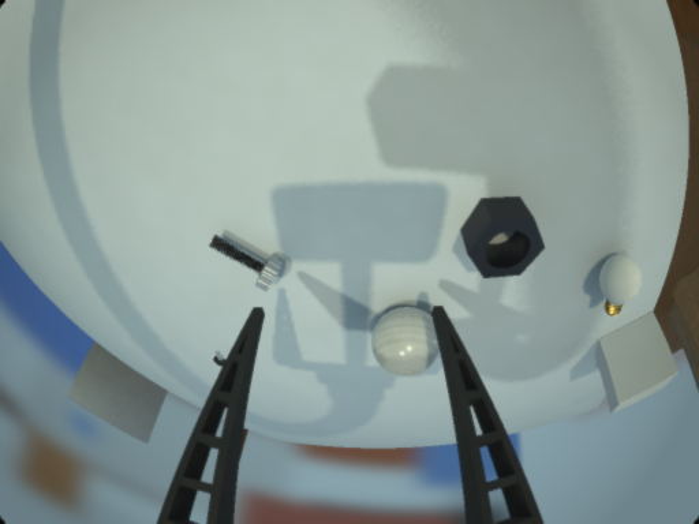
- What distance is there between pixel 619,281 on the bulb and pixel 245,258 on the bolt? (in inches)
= 8
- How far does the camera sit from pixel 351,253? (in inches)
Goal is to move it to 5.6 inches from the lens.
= 5.3
